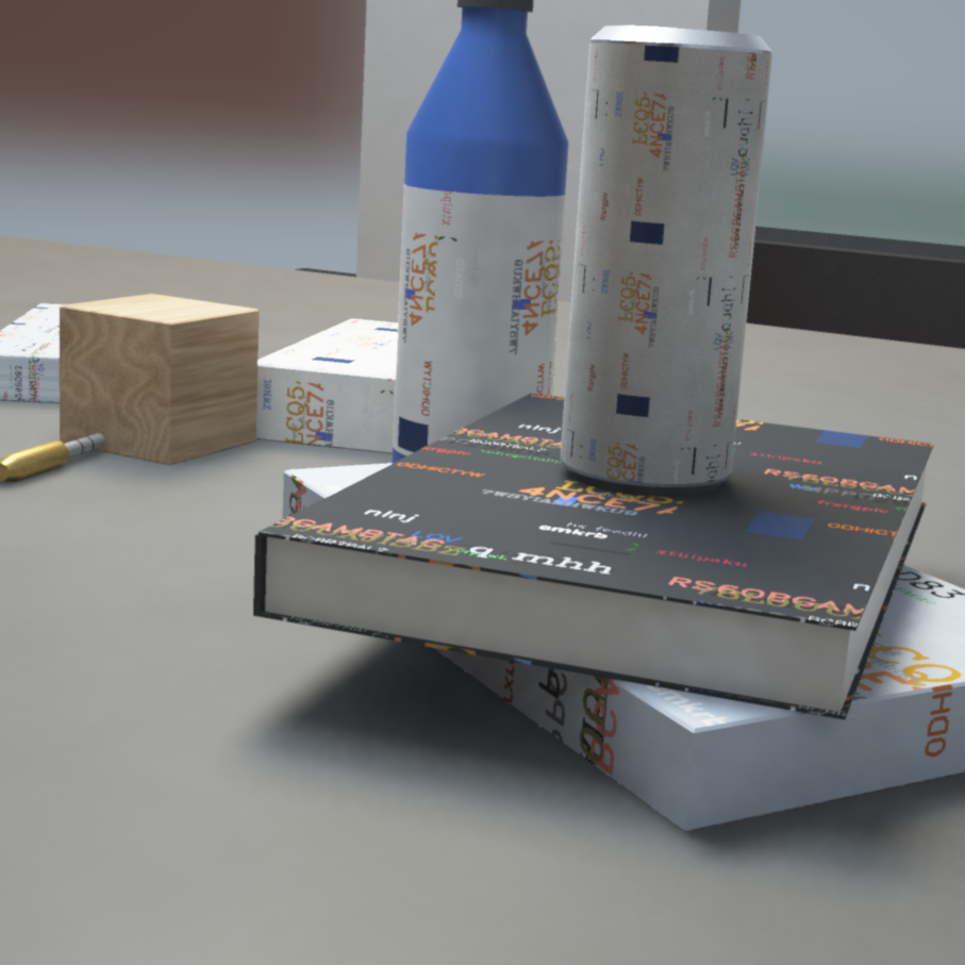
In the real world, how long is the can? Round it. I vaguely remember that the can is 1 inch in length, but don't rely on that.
5 inches
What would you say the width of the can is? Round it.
2 inches
